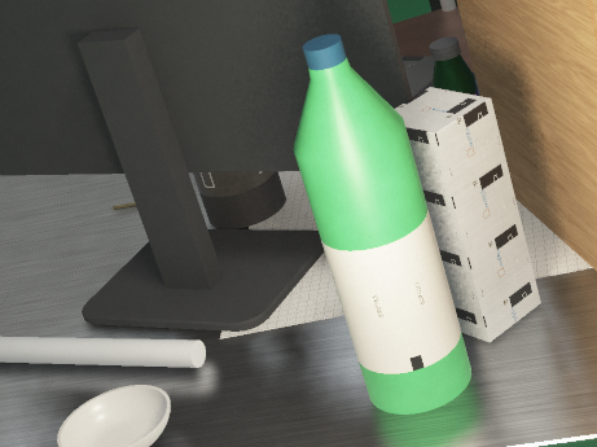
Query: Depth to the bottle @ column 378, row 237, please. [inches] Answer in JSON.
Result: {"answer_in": 44}
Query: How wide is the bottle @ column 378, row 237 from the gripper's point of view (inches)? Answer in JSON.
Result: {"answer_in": 3}
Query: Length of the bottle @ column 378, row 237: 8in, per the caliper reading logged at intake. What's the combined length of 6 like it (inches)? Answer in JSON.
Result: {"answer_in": 48}
